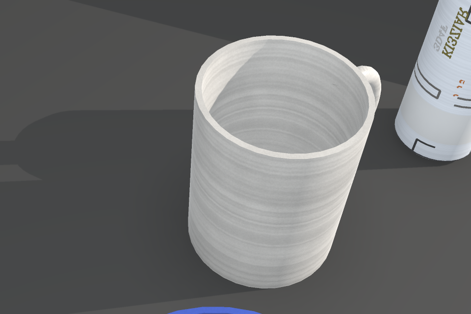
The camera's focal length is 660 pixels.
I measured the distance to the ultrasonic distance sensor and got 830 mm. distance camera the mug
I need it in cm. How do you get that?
Actual size: about 7.9 cm
Edge pixels: (192, 135), (350, 187)
Apparent size = sqrt((350 - 192)^2 + (187 - 135)^2) = 166 px
Depth = focal length * actual size / apparent size = 660 * 7.9 / 166 = 31.4 cm
